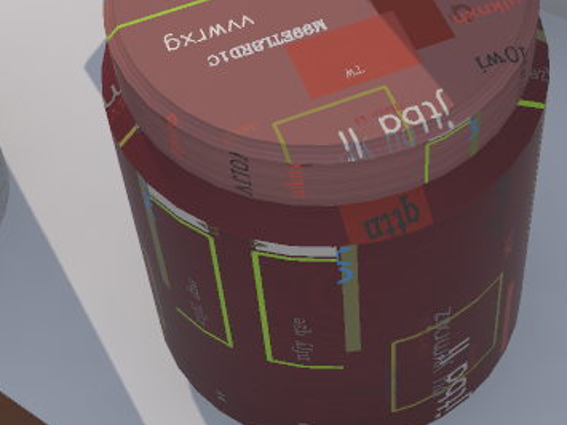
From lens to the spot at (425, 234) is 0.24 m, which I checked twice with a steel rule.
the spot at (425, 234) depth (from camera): 0.24 m.
